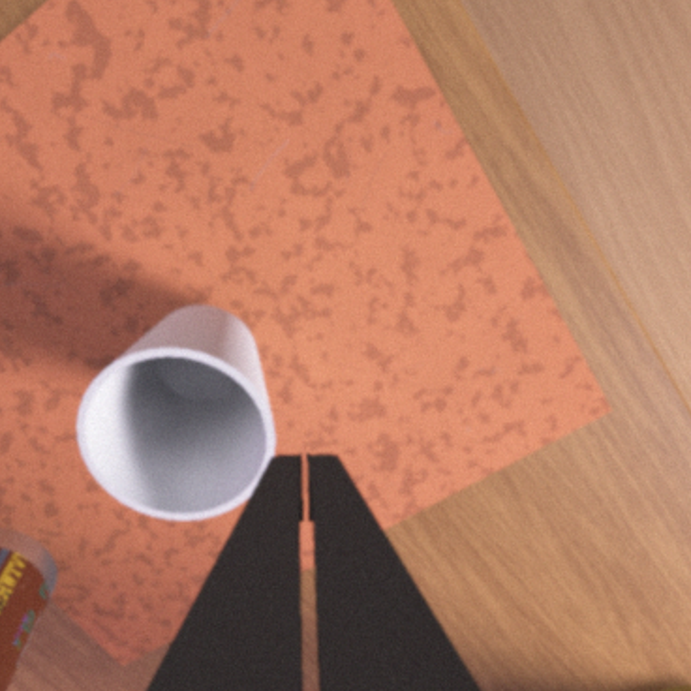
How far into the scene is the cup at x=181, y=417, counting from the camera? 29.8 cm
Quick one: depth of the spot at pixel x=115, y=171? 27.4 cm
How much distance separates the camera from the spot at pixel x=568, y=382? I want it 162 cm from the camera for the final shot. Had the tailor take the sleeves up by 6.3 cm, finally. 32.8 cm
